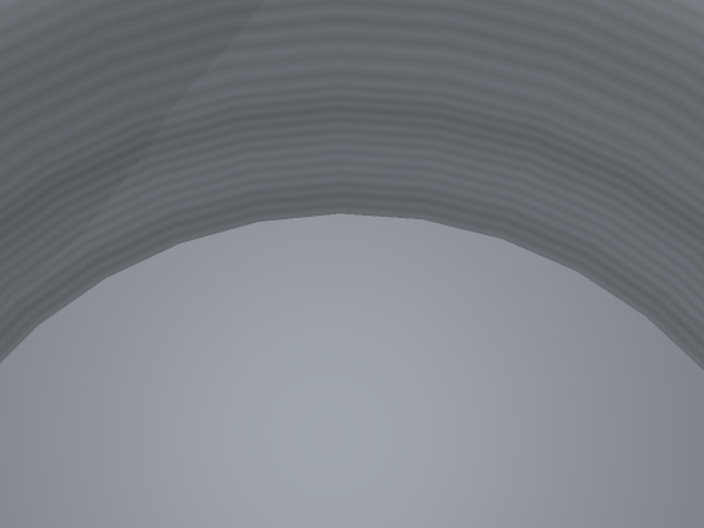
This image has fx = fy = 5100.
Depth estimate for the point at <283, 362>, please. Approximately 0.616 metres.
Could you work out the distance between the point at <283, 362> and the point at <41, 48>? Somewhere around 0.048 metres.
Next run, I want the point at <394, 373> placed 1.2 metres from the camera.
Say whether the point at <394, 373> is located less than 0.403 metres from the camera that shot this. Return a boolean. False
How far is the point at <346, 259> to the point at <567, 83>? About 0.034 metres.
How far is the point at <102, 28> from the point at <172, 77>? It comes to 0.01 metres.
